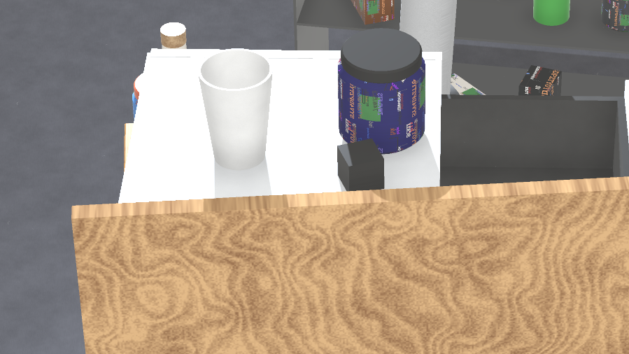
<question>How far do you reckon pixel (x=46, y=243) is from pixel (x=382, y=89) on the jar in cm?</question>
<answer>222 cm</answer>
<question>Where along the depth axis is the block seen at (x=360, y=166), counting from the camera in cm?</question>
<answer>231 cm</answer>
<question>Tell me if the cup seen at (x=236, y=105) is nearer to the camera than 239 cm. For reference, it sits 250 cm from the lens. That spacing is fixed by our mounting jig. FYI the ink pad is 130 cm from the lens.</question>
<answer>no</answer>
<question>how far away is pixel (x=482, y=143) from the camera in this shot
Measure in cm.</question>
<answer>277 cm</answer>
